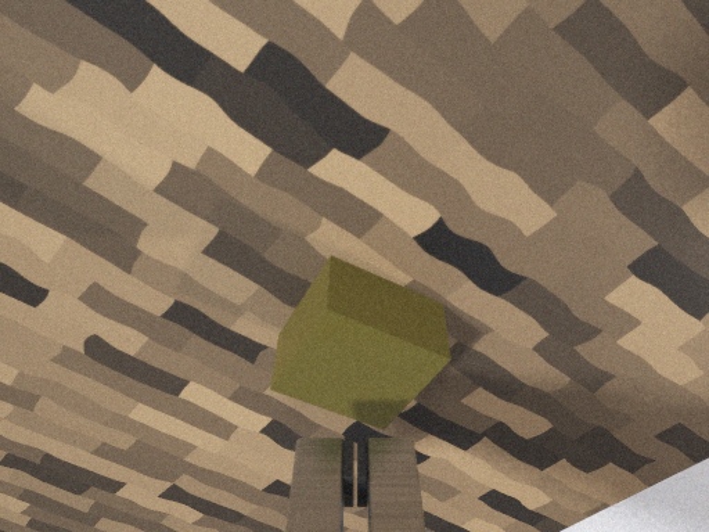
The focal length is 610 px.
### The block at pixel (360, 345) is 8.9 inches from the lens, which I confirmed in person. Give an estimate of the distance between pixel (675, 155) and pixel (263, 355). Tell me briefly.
Straight-line distance, pixel (675, 155) to pixel (263, 355): 7.1 inches.

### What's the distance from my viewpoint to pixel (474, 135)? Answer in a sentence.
Pixel (474, 135) has a depth from the camera of 8.1 inches.

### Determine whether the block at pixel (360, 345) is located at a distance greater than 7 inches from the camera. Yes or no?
Yes

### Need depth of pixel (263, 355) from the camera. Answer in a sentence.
Pixel (263, 355) is at a depth of 10.8 inches.

